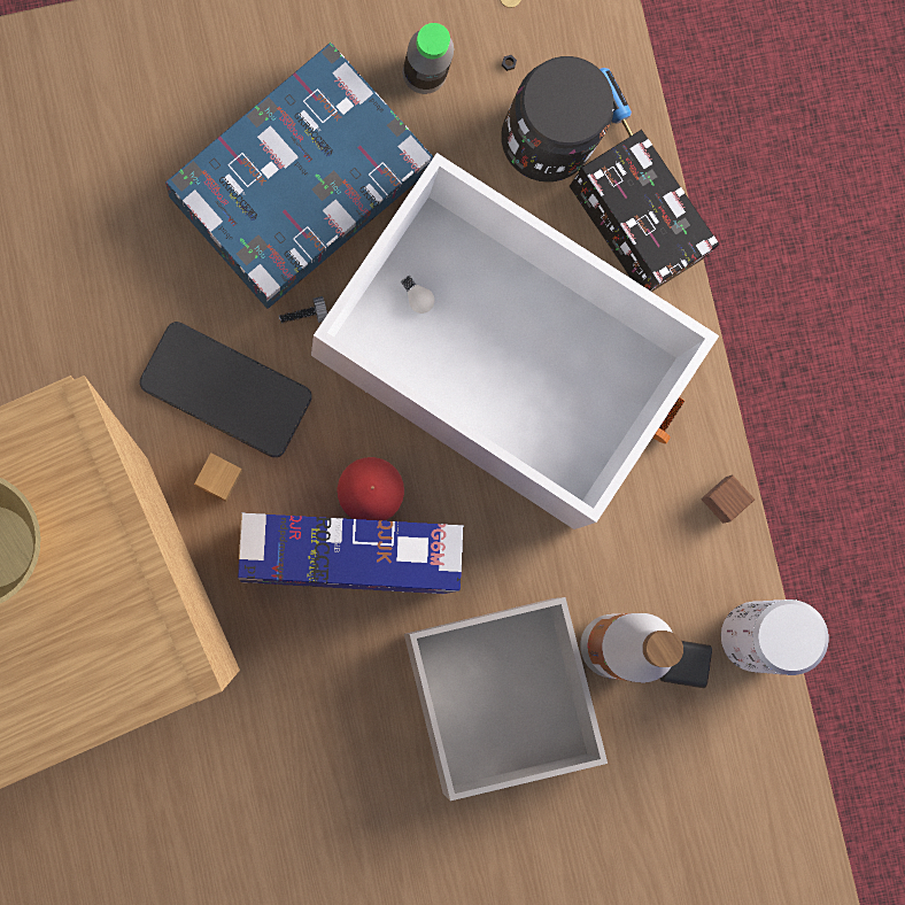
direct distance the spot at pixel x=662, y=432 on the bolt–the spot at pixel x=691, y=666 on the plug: 0.22 metres
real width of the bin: 0.16 metres
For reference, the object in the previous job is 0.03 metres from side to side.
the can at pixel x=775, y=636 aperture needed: 0.06 metres
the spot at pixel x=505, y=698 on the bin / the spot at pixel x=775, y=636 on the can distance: 0.26 metres
